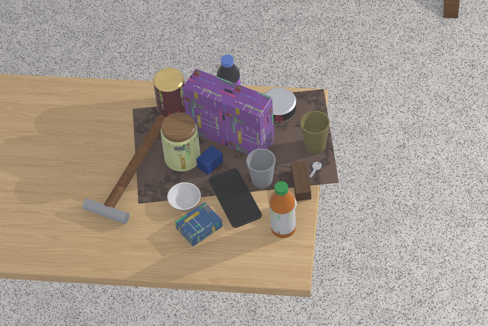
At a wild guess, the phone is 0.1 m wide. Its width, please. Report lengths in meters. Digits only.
0.08
